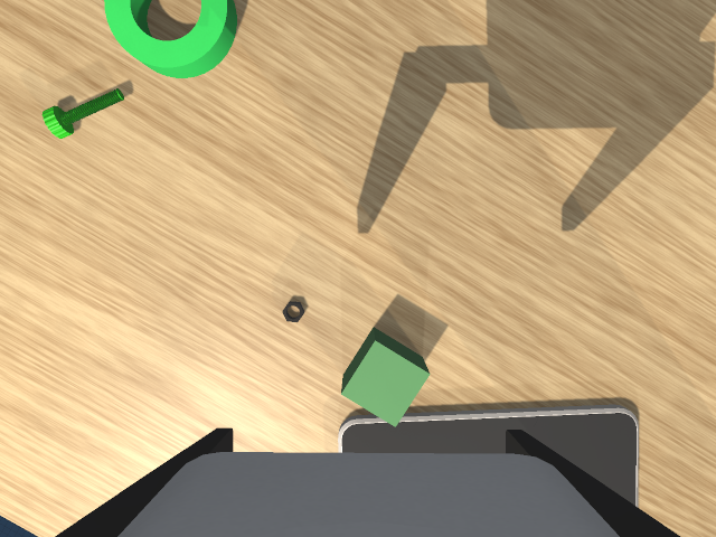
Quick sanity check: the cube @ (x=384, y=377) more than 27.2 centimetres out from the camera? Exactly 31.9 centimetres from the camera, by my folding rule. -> Yep.
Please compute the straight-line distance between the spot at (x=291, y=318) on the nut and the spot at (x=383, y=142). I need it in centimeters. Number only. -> 13.1
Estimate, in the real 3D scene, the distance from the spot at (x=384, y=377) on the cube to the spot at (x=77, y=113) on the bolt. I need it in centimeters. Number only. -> 25.2
